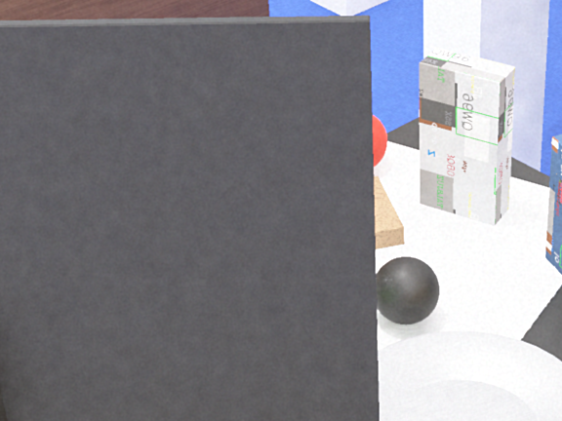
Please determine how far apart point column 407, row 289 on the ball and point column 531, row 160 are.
~147 cm
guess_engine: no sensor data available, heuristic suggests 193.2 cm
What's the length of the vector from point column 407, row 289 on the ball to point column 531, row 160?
~147 cm
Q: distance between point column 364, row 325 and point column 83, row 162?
~22.6 cm
